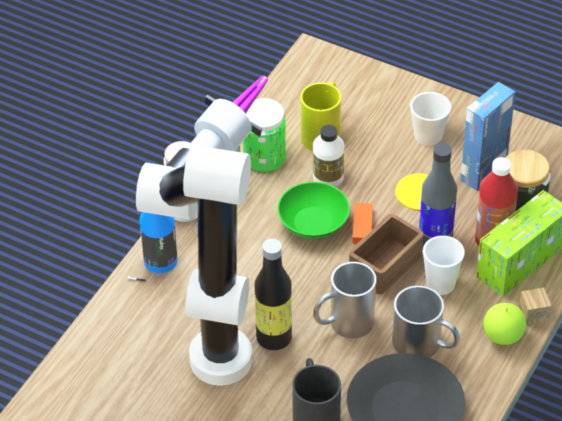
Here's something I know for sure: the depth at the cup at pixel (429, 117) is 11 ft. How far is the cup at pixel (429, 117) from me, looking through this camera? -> 11 ft
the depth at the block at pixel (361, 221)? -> Around 10.5 ft
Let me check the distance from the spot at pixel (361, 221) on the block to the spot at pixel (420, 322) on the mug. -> Around 0.8 ft
